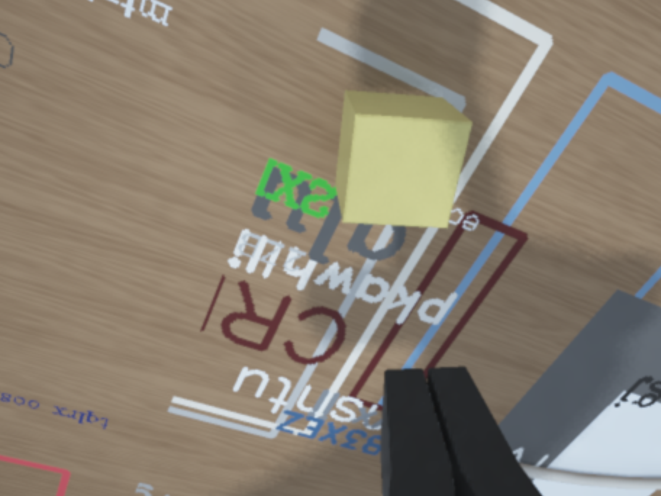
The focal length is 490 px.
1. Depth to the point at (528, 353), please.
226 millimetres
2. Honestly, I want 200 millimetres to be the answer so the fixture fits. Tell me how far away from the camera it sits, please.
226 millimetres
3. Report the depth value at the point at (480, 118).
172 millimetres
